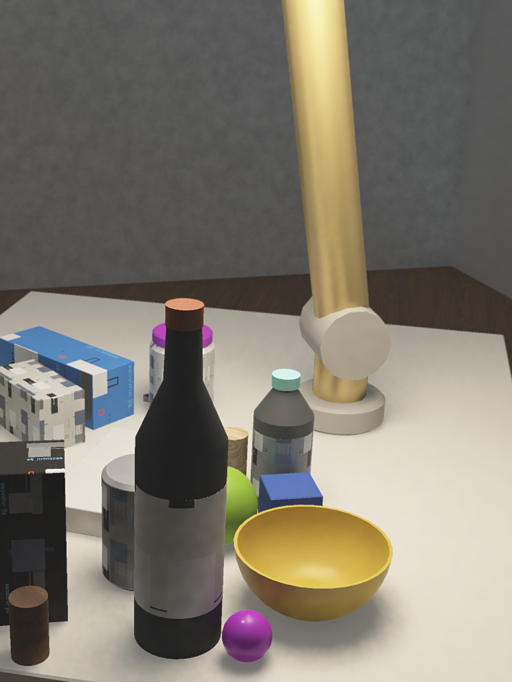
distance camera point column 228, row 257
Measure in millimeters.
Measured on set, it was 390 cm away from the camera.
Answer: 3900
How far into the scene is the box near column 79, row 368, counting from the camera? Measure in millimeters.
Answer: 1041
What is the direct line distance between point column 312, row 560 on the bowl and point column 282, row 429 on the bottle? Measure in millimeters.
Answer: 117
